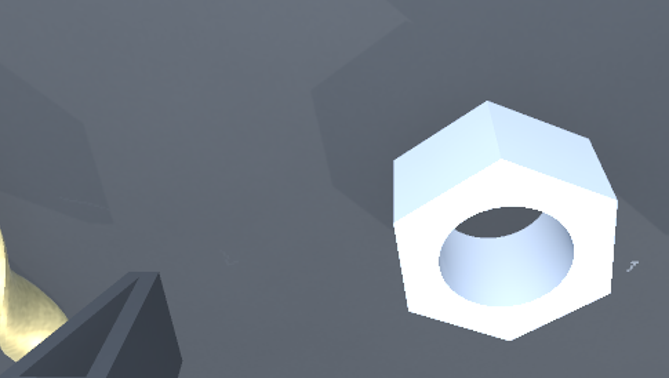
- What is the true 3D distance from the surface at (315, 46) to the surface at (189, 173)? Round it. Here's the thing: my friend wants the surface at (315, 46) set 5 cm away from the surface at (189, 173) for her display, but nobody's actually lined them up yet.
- 3 cm
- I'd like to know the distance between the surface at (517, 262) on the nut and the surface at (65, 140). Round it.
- 6 cm
